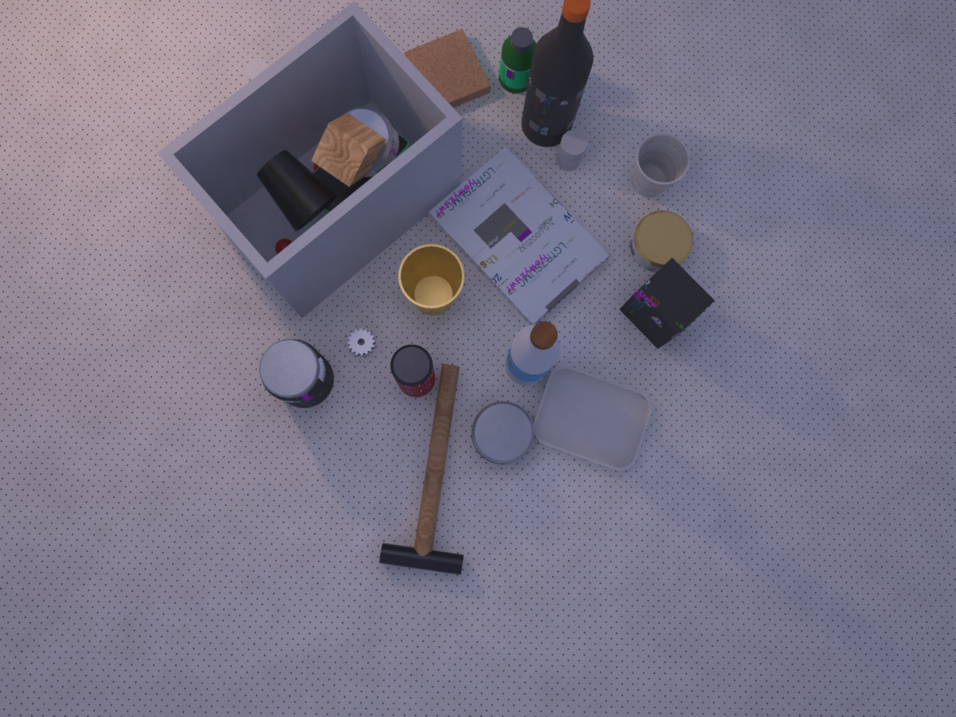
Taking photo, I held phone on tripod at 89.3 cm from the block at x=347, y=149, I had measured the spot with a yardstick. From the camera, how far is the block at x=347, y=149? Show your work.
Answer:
Distance from the camera ≈ 89.3 cm, as given
Answer: 89.3 cm
